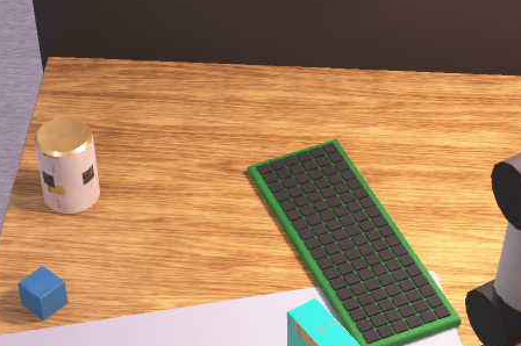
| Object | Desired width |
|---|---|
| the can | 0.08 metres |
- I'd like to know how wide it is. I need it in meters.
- 0.07 metres
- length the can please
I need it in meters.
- 0.13 metres
